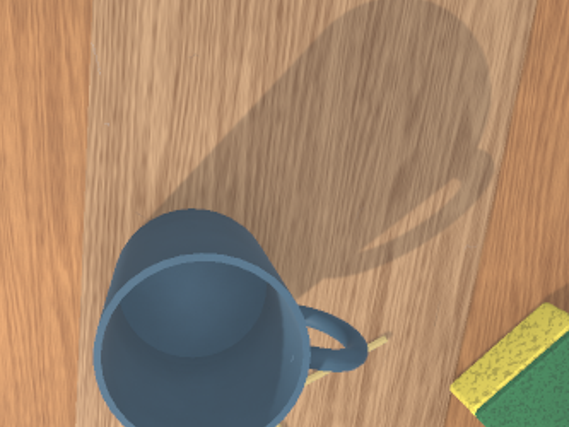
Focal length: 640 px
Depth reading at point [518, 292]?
Around 38 centimeters
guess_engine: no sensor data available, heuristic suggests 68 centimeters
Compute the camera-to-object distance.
Around 38 centimeters
